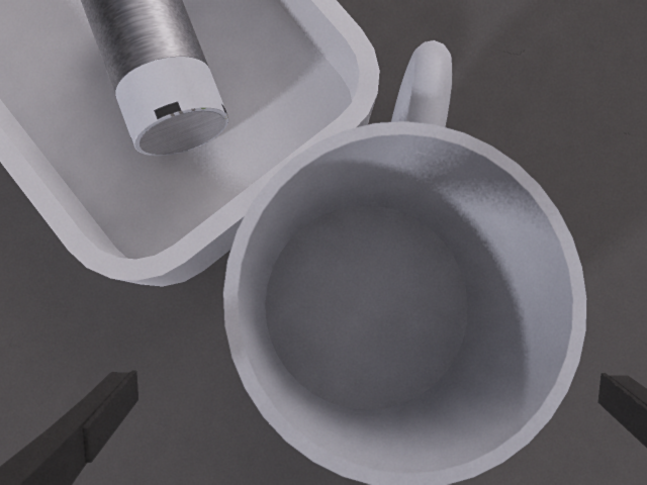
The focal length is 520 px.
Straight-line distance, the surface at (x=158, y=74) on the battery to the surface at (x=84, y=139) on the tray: 50 mm.
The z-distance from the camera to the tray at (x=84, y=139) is 192 mm.
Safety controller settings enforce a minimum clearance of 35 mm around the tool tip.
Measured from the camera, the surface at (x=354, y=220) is 190 mm away.
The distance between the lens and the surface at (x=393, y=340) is 184 mm.
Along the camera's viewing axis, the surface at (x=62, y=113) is 193 mm out.
